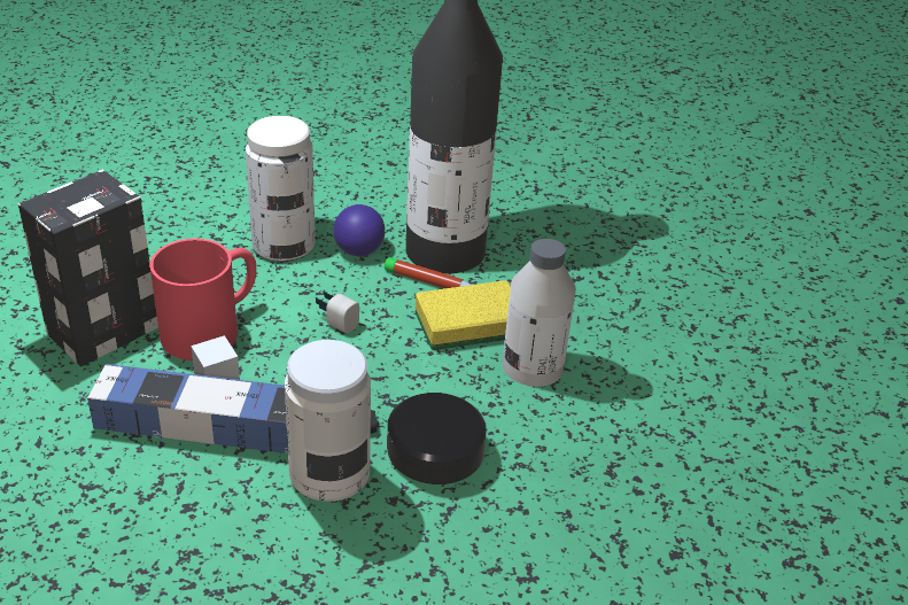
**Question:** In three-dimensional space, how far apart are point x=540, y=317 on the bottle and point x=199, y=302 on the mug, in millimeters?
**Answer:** 314 mm.

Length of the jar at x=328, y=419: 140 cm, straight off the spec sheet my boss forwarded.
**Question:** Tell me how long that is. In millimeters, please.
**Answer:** 140 cm can't be right. It looks like about 136 mm.

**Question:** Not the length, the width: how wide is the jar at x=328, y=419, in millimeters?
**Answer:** 67 mm.

